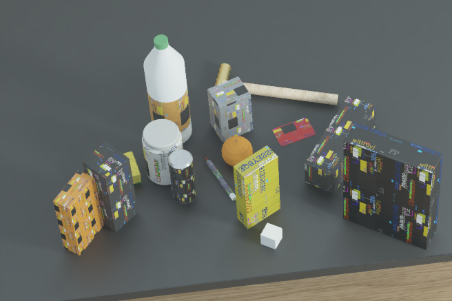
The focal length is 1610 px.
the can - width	5 centimeters
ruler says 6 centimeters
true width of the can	6 centimeters
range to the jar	390 centimeters
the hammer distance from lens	416 centimeters
